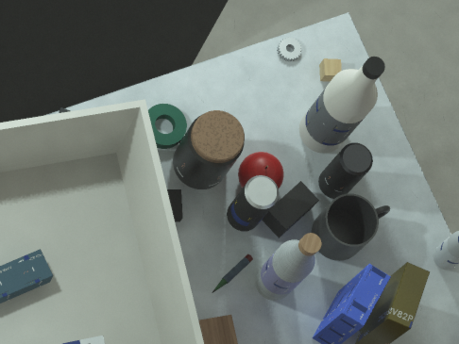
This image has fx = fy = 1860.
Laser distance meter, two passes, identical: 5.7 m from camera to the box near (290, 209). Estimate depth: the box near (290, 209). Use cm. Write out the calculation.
Depth: about 570.0 cm (as stated)
No estimate is needed, so the answer is 570.0 cm.
